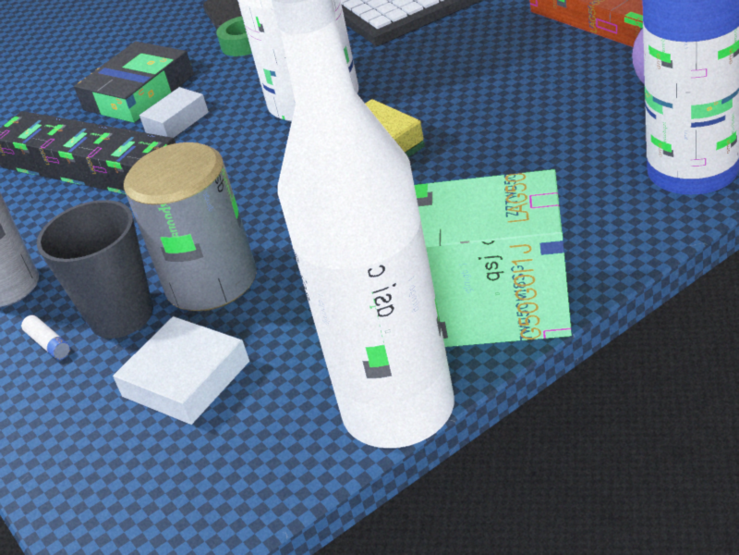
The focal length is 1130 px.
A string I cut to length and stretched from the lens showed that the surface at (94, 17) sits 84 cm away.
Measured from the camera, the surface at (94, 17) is 84 cm away.
